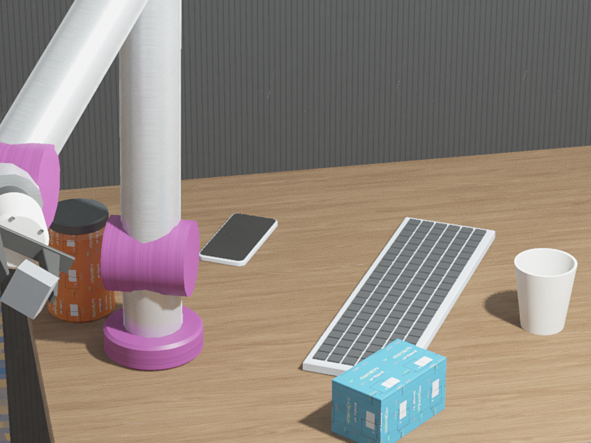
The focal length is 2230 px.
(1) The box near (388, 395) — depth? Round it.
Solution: roughly 2.6m
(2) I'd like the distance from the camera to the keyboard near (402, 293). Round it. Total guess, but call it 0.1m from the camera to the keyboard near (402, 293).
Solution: roughly 2.9m
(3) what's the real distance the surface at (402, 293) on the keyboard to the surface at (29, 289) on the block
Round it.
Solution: roughly 0.8m
